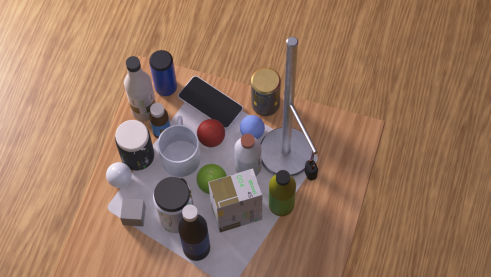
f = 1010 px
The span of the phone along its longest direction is 0.15 meters.
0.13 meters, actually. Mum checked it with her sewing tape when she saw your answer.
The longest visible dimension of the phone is 0.13 meters.
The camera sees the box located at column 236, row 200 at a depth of 1.86 meters.
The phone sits 2.09 meters from the camera.
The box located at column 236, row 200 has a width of 0.1 meters.
